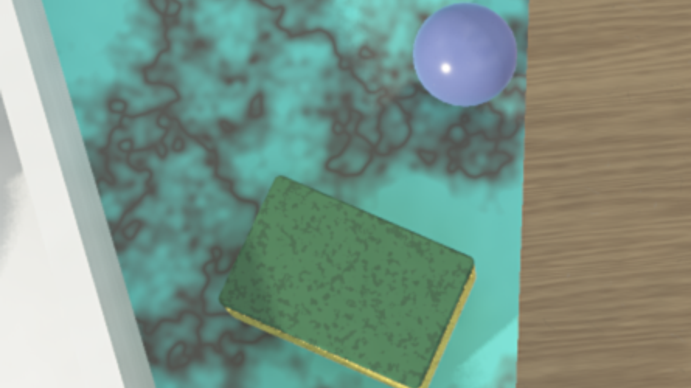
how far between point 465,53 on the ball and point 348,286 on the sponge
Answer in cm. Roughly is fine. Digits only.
10
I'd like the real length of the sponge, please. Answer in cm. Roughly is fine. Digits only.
9
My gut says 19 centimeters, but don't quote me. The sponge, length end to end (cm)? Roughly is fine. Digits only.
9
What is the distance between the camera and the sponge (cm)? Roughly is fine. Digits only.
72
